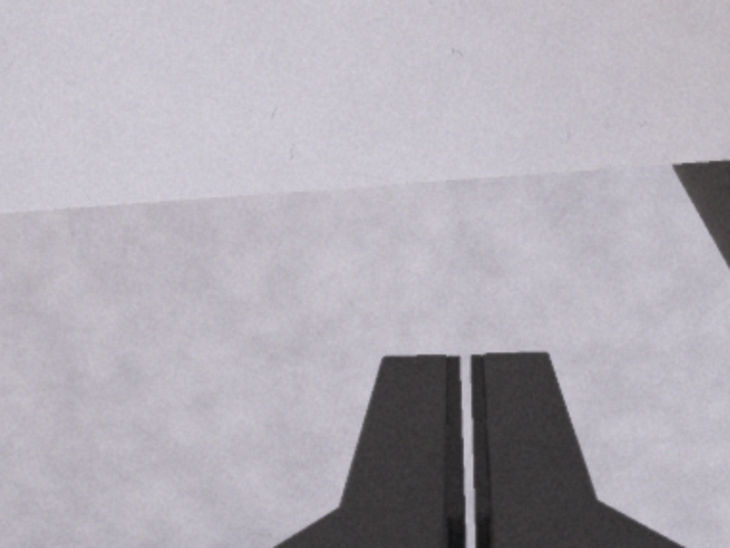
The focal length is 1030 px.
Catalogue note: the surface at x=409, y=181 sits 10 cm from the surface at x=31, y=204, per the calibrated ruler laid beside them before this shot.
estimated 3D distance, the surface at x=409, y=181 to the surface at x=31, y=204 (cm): 10
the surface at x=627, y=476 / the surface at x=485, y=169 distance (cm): 94
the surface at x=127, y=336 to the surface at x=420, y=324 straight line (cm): 30
